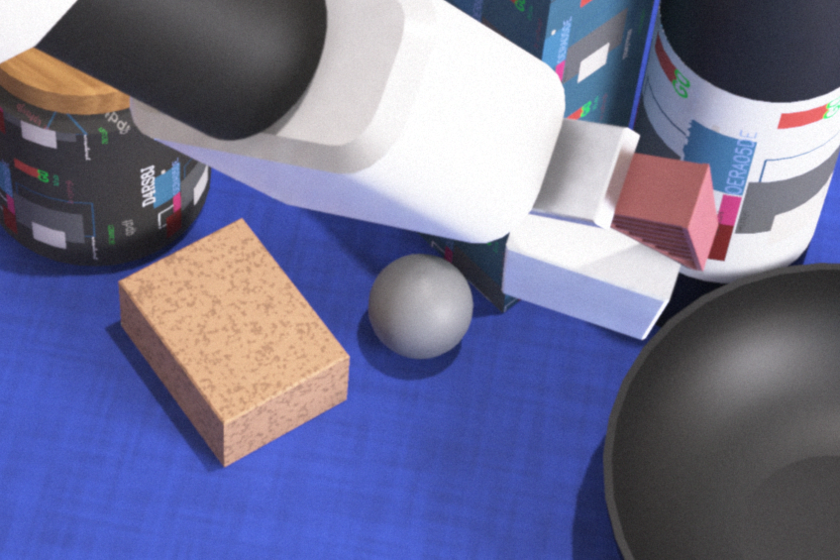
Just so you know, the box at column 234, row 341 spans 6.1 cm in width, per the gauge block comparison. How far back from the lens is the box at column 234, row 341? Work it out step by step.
Actual span ≈ 6.1 cm (given)
Edges: (166, 388), (298, 292)
Span in pixels = sqrt((298 - 166)^2 + (388 - 292)^2) = 163 px
Focal length ≈ 2560 px
Distance = focal length * actual span / span in pixels = 2560 * 6.1 / 163 = 95.8 cm
